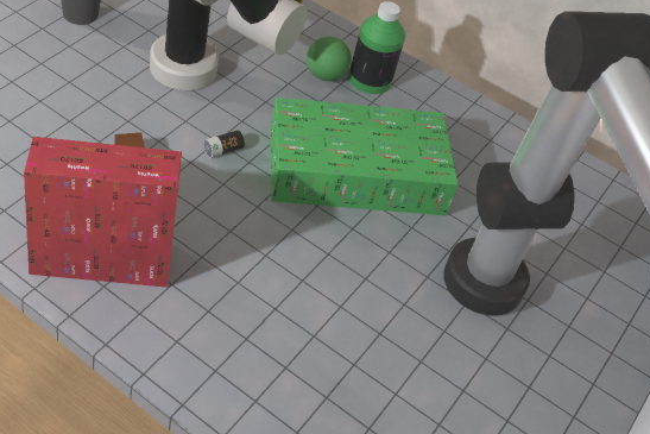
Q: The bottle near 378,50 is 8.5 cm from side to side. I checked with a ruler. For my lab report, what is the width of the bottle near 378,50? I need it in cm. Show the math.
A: Actual size ≈ 8.5 cm (your figure)
So the width is 8.5 cm.
